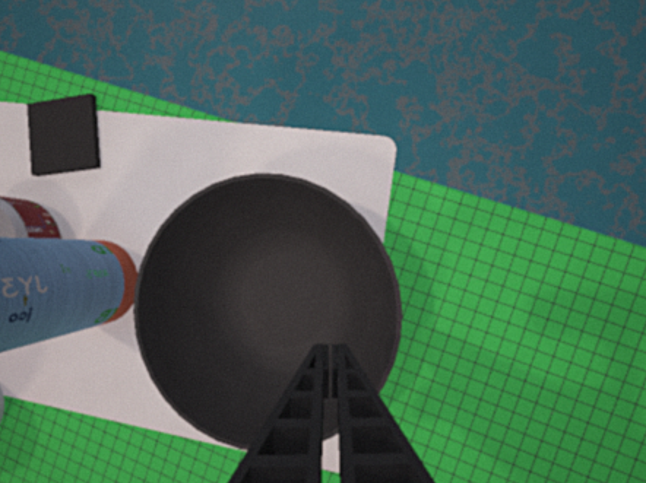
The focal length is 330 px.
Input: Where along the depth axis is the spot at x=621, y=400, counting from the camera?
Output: Roughly 208 mm.
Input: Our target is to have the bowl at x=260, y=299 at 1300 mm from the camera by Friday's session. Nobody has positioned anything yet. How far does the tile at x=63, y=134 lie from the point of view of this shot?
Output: The depth is 280 mm.
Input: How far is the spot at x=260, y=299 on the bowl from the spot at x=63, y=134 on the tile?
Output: It's about 216 mm.
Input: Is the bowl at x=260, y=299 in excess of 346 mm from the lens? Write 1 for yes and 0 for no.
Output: 0
